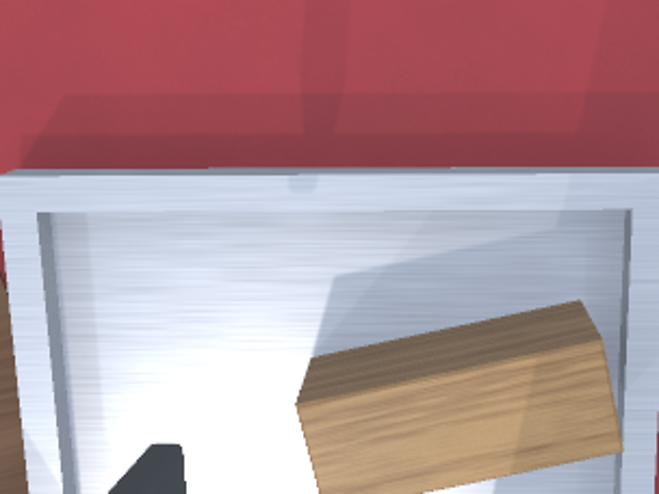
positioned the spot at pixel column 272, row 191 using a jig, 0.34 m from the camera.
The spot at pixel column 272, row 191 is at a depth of 0.34 m.
